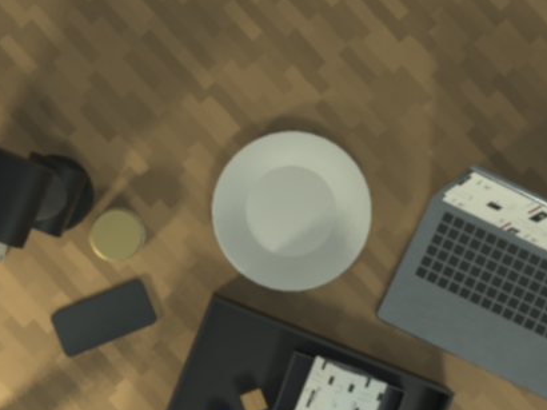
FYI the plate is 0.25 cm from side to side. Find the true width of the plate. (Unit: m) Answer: It looks closer to 0.25 m, so I'd double-check that 0.25 cm.
